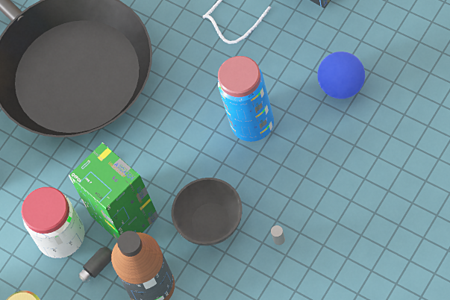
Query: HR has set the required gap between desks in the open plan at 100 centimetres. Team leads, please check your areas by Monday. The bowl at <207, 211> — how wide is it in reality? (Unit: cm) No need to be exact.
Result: Around 10 centimetres.
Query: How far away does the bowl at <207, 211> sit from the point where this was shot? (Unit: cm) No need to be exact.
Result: Around 220 centimetres.
